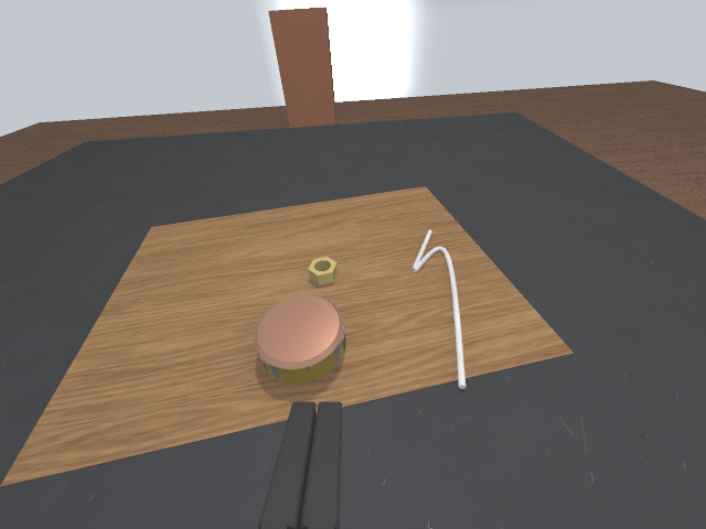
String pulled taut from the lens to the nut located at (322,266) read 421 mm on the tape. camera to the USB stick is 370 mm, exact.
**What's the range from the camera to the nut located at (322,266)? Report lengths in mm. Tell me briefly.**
The distance between the lens and the nut located at (322,266) is 421 mm.

